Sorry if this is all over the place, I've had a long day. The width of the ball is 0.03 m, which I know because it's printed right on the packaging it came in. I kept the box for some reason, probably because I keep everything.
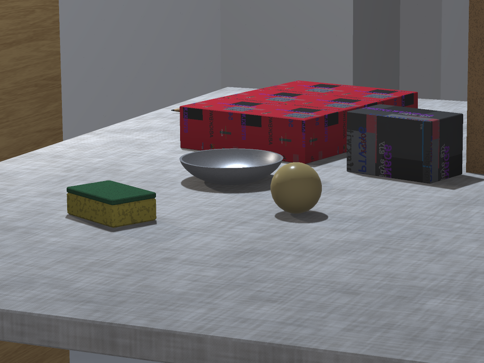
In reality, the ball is 0.03 m wide.
